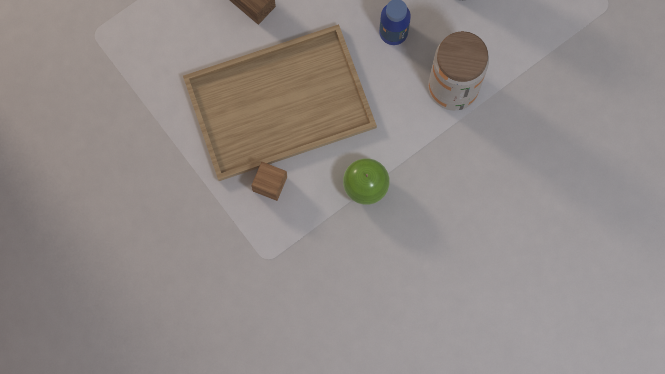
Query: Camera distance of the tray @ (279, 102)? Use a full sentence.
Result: The camera is separated from the tray @ (279, 102) by 193 cm.
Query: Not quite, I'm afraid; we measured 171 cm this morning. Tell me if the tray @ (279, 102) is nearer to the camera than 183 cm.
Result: yes
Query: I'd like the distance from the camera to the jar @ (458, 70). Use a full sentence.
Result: The depth at the jar @ (458, 70) is 159 cm.
